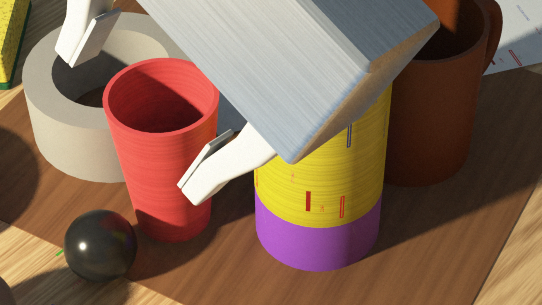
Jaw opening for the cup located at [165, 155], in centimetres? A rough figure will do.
6 centimetres
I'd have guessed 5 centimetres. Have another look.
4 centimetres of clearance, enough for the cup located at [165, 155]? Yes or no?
no
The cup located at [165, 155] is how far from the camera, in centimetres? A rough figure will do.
61 centimetres
